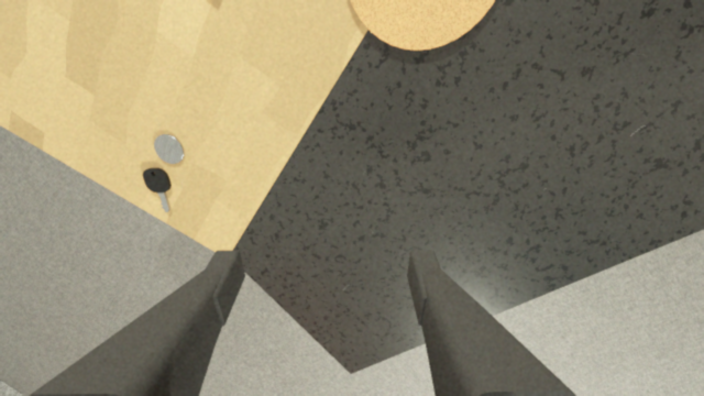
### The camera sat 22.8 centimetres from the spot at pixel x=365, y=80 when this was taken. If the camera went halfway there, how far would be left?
11.4 centimetres.

